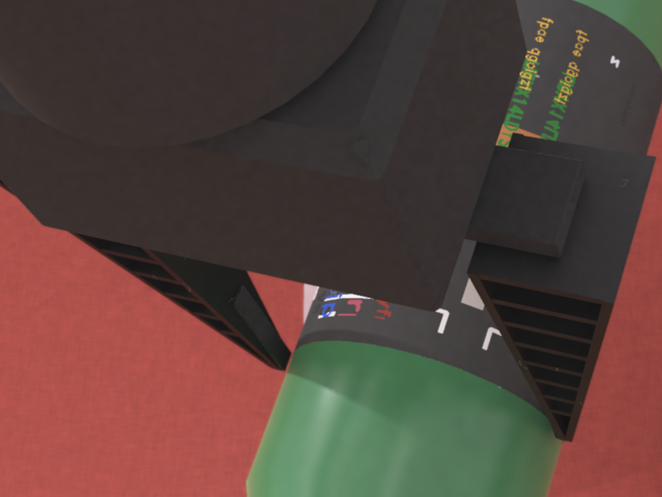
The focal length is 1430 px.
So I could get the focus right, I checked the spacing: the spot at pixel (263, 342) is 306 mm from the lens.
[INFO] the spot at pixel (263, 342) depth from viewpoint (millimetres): 306
